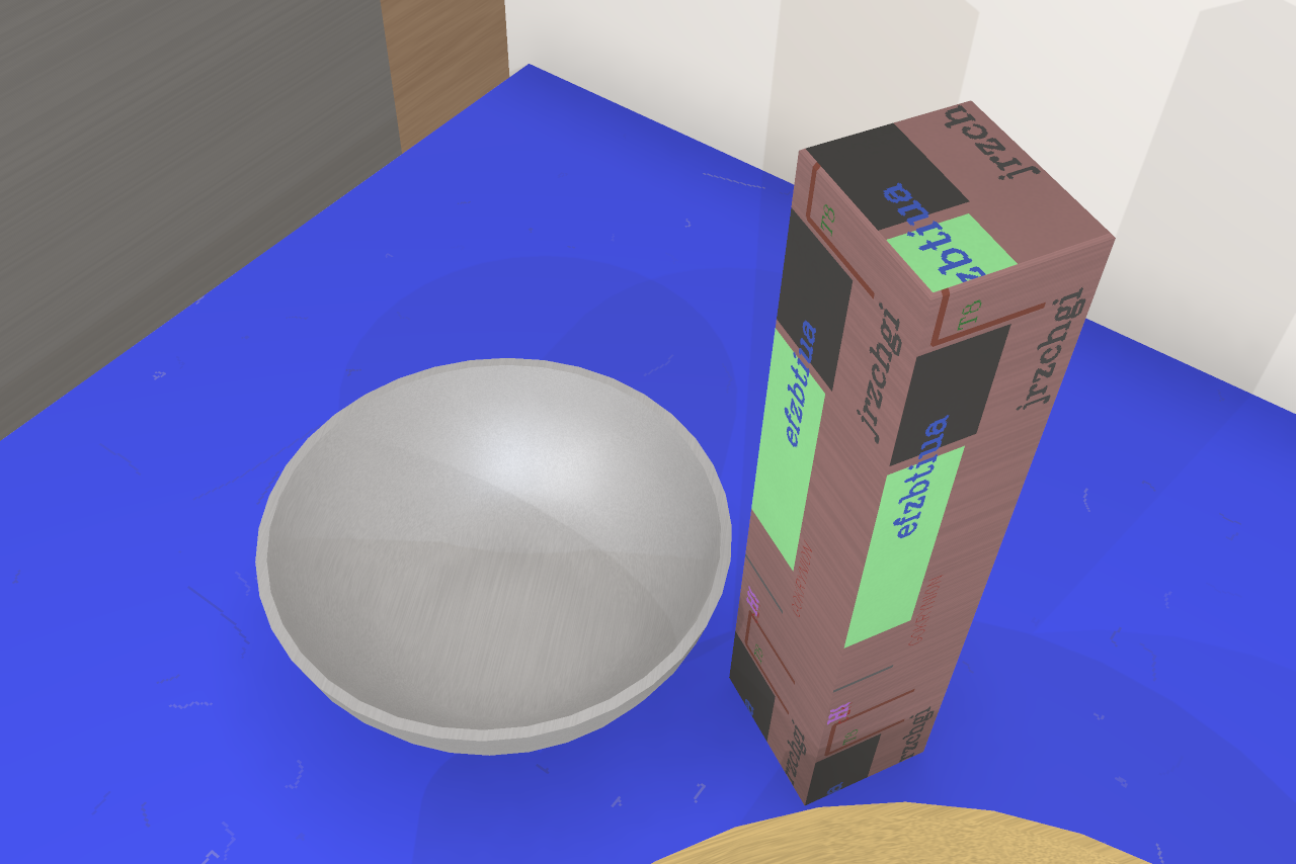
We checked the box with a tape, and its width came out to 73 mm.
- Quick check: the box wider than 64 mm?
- Yes.
